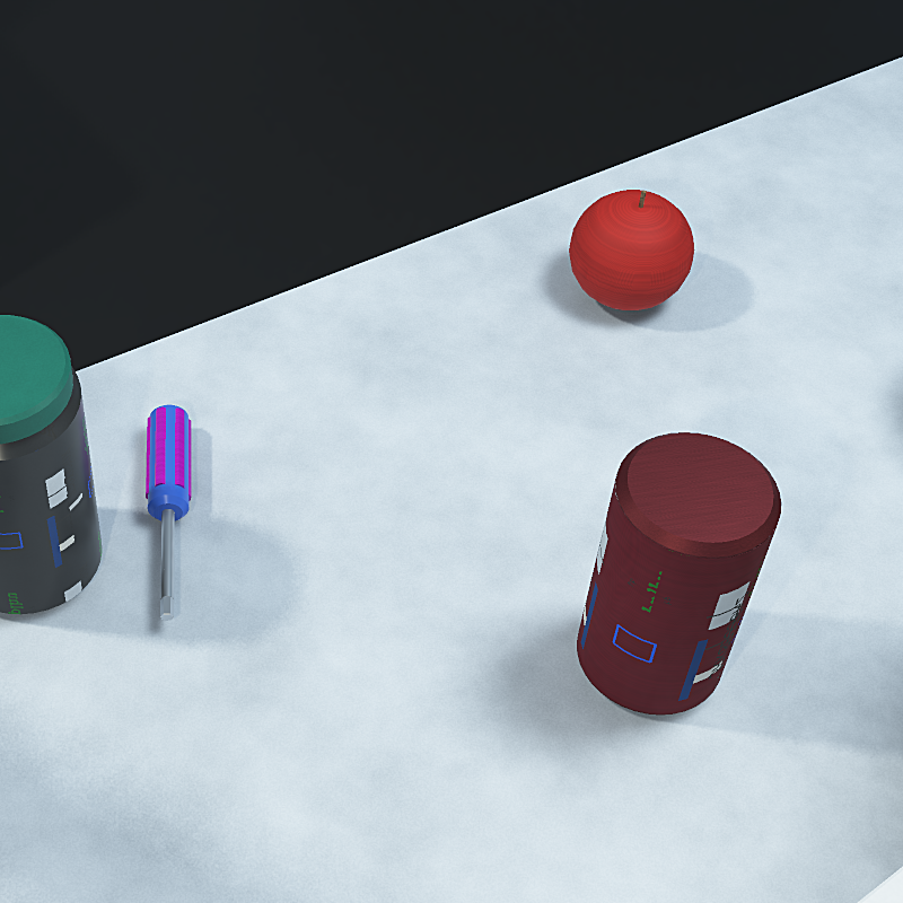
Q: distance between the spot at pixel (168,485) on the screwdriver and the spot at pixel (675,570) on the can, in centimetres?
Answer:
25.6 cm
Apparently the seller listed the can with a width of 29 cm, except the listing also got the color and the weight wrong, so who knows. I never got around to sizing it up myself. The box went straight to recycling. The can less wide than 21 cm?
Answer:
Yes
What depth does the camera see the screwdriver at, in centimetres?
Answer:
77.5 cm
